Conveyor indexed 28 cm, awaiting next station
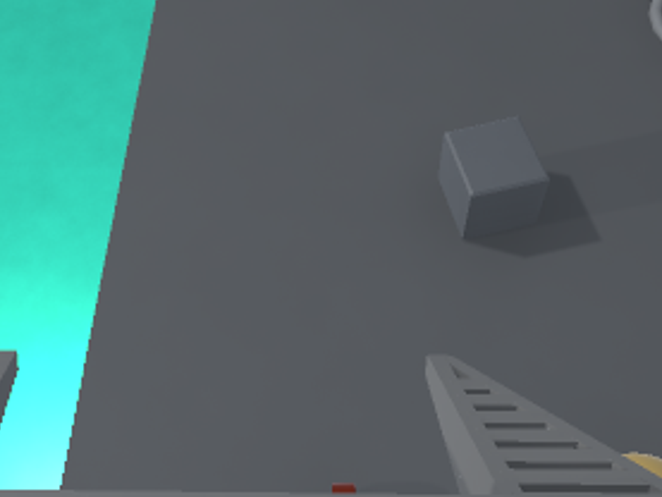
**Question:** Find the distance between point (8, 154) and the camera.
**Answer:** The camera is 140.1 cm from point (8, 154).

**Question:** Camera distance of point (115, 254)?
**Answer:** Roughly 43.3 cm from the viewpoint.

